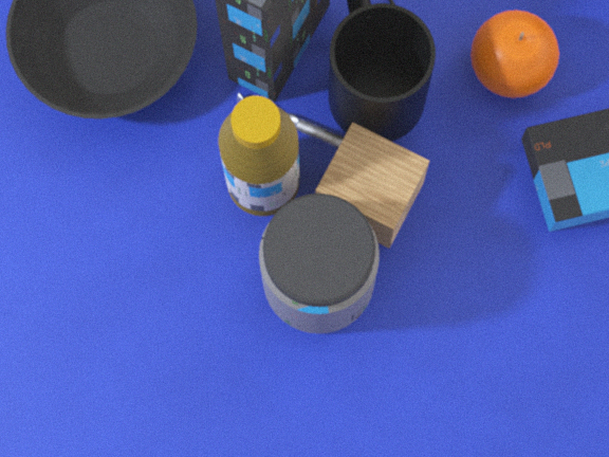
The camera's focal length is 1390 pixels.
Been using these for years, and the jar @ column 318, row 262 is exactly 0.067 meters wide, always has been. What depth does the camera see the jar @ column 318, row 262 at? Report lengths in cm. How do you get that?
True size = 6.7 cm (from the question)
Endpoints: (260, 263), (377, 263)
Size in pixels = 377 - 260 = 117 px
Depth = focal length * true size / size in pixels = 1390 * 6.7 / 117 = 79.6 cm
